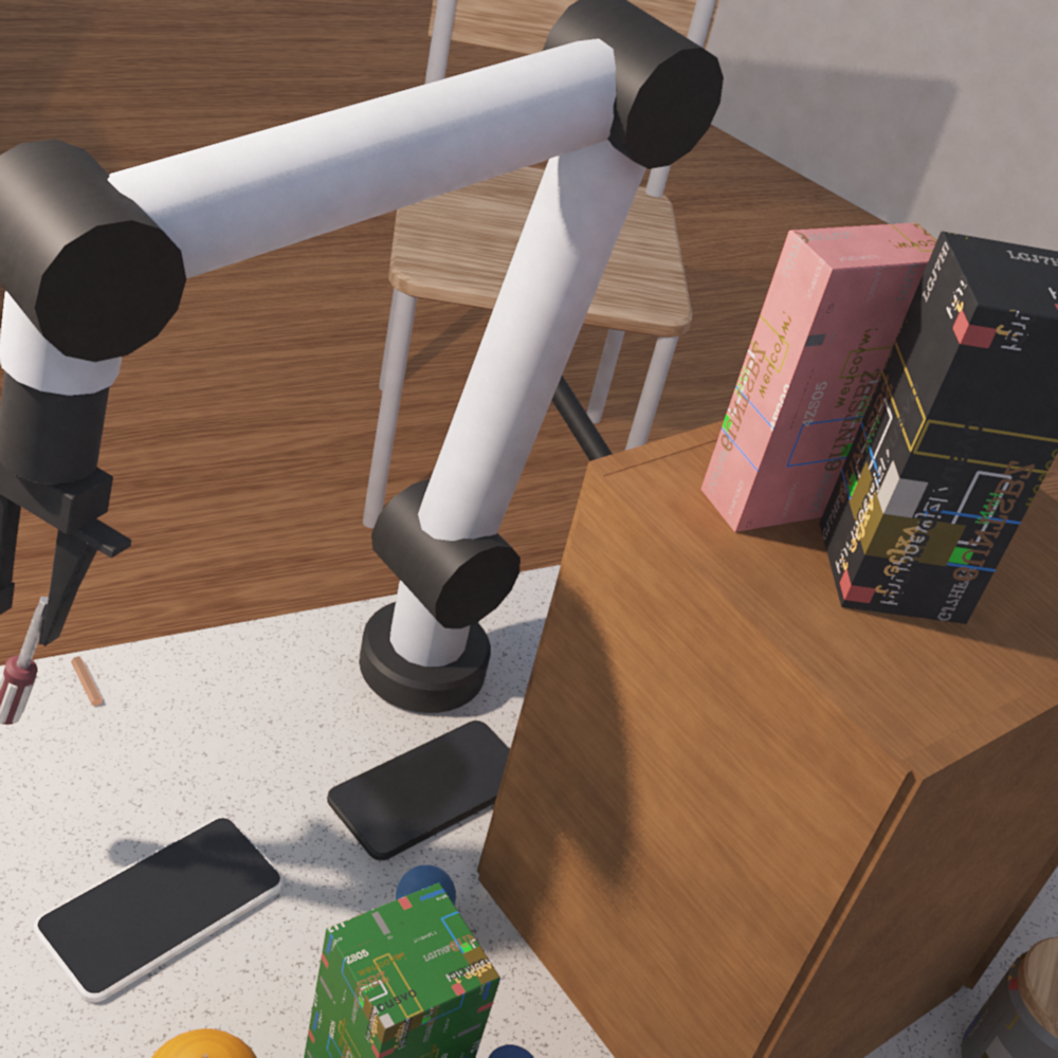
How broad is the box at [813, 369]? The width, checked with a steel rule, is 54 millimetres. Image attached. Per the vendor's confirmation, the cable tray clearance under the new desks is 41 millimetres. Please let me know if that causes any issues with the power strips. 54 millimetres
